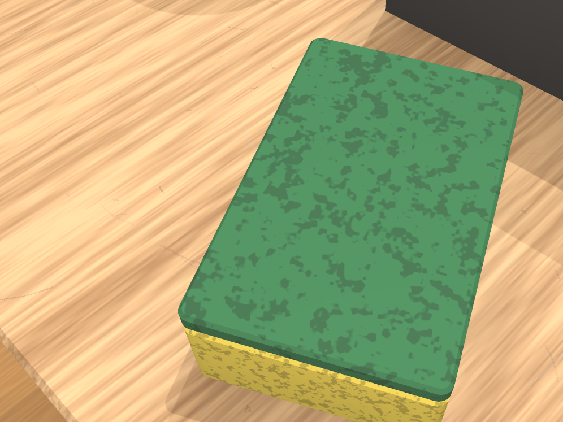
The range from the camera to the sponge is 0.177 m.
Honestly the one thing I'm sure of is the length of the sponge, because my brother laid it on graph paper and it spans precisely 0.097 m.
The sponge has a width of 0.06 m.
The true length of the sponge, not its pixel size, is 0.097 m.
